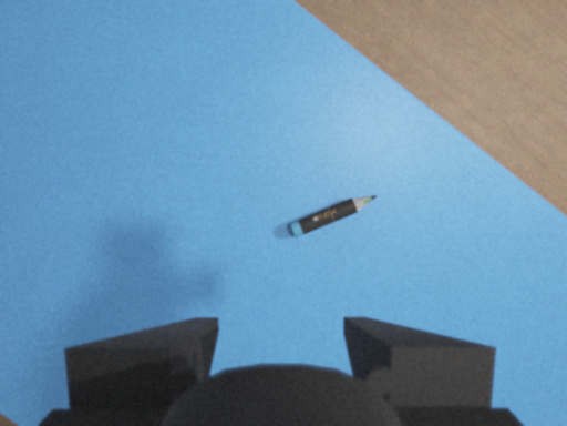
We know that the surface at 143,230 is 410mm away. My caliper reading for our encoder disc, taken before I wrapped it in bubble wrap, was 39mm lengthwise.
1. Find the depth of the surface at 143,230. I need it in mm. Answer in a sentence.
It's 410mm, as stated.
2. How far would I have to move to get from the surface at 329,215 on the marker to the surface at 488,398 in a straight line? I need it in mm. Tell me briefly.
Straight line: 320mm.
